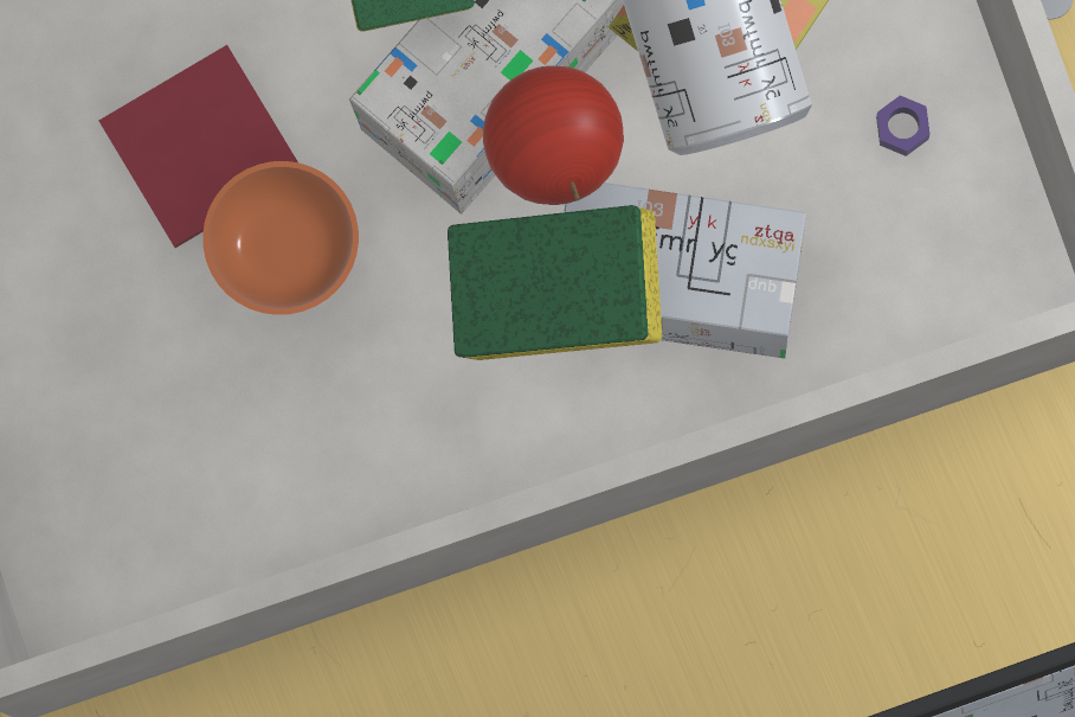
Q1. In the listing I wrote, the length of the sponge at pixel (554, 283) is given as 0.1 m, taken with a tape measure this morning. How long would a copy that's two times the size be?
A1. 0.2 m

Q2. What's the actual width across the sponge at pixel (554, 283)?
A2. about 0.06 m

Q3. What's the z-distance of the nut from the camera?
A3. about 2.02 m

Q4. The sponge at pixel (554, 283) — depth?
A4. about 1.93 m

